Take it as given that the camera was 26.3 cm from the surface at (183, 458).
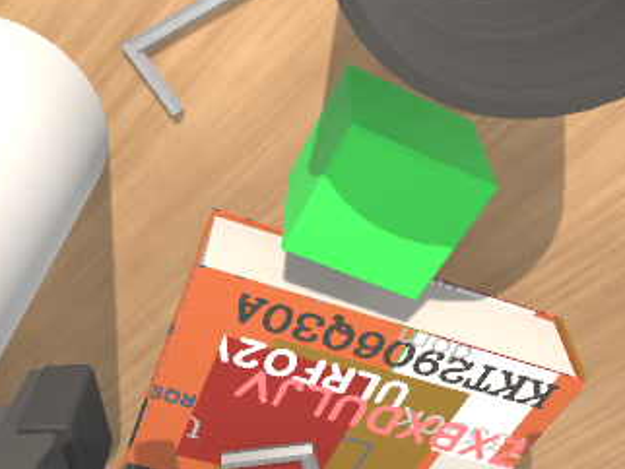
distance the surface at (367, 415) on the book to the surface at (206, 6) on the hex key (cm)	15
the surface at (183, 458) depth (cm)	26.3
